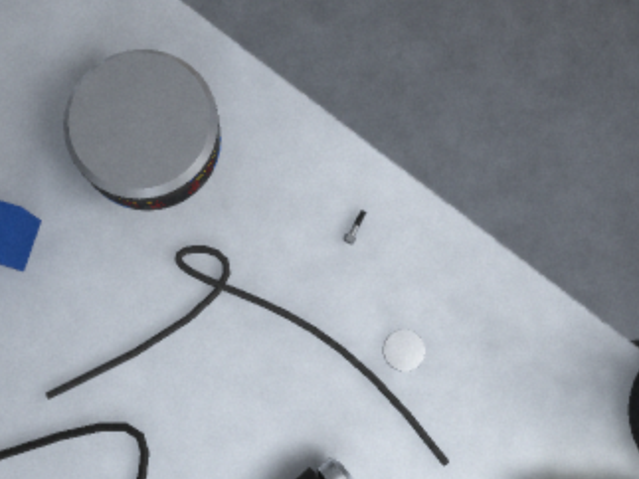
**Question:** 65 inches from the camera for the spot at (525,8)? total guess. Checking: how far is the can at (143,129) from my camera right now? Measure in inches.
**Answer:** 13.2 inches from the camera.

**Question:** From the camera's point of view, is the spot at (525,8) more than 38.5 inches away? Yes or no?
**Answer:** Yes.

